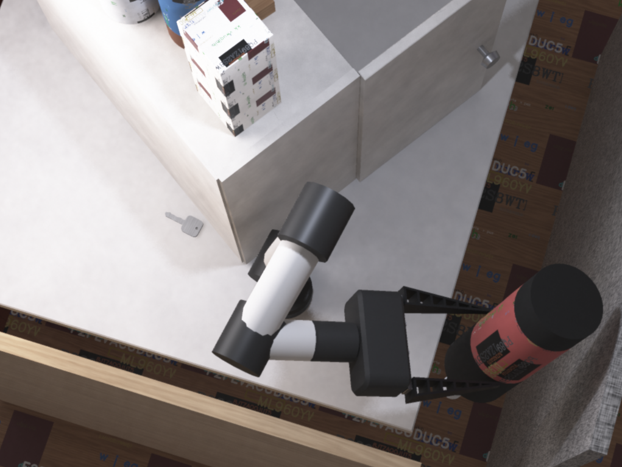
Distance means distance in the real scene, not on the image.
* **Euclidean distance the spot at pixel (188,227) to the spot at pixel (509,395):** 3ft
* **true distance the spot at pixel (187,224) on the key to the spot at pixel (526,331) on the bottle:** 2.2ft
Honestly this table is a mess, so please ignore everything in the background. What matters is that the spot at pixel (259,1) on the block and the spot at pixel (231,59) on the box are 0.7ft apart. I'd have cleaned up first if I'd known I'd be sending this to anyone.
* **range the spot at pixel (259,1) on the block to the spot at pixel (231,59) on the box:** 0.7ft
